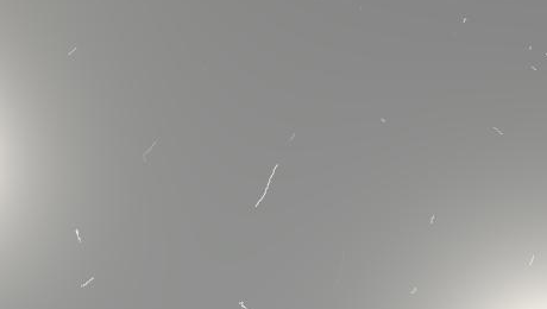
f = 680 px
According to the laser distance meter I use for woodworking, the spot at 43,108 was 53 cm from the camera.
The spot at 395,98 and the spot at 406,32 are 7.3 cm apart.
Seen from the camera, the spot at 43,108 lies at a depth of 53 cm.
